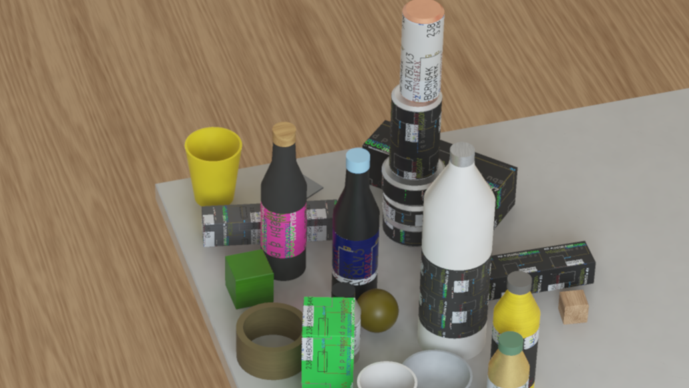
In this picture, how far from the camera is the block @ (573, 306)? approx. 3.57 m
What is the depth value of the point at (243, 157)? approx. 5.34 m
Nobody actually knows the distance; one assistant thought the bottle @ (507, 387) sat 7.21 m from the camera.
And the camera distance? approx. 3.36 m
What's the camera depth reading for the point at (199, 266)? approx. 3.66 m
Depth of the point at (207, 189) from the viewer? approx. 3.72 m
